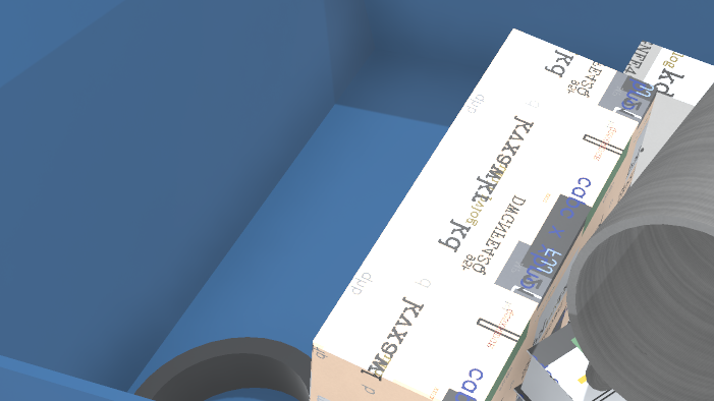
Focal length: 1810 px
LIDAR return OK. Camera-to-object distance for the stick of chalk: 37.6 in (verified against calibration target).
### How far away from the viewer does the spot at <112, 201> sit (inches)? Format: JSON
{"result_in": 31.5}

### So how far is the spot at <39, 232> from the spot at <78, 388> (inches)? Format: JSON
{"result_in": 8.7}

